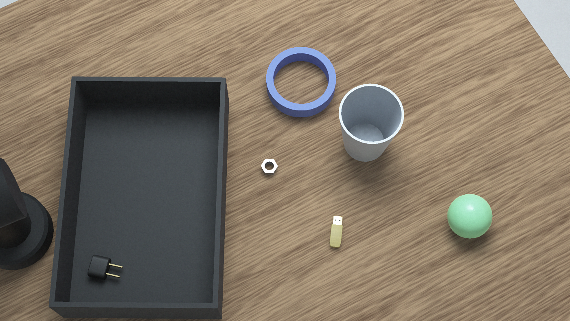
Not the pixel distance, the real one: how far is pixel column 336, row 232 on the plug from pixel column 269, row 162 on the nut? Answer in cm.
13.1cm.
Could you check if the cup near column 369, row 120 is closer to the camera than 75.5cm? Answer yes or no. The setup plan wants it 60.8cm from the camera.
No.
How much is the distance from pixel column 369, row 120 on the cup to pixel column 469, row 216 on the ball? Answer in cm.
19.1cm.
